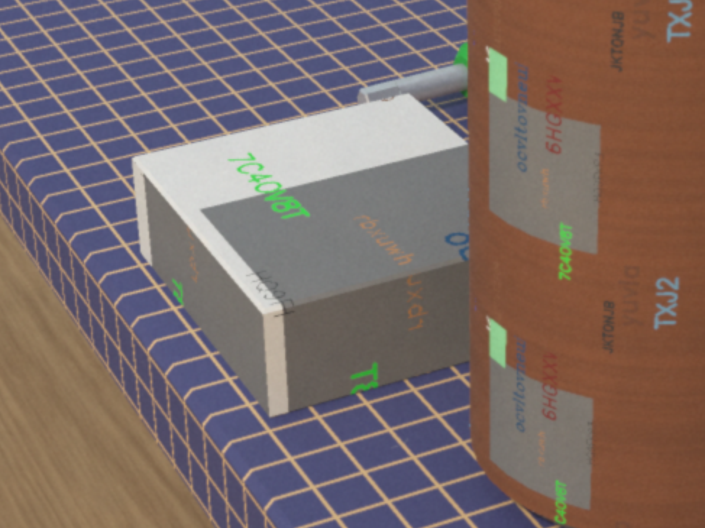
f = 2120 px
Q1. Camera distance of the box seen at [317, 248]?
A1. 18.5 inches

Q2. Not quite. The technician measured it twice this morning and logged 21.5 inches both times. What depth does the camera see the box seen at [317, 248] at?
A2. 21.5 inches

